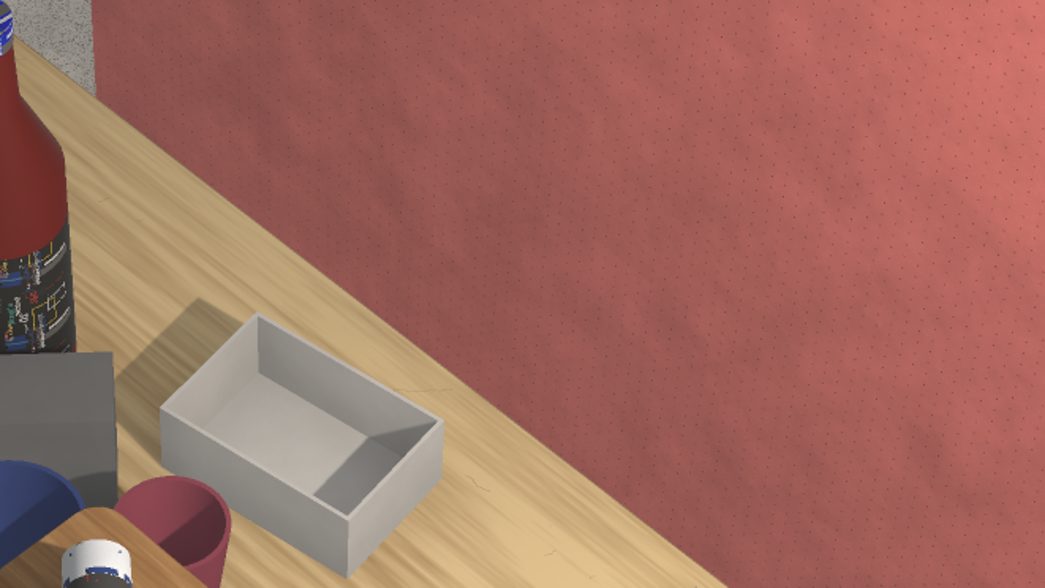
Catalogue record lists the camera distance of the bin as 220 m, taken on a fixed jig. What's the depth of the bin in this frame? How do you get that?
220 m can't be right, so I'll go by the picture.
Physical size ~ 14.7 cm
Edges: (193, 377), (412, 510)
Apparent size = sqrt((412 - 193)**2 + (510 - 377)**2) = 256 px
Focal length ~ 3810 px
Depth = focal length * physical size / apparent size = 3810 * 14.7 / 256 = 218.8 cm
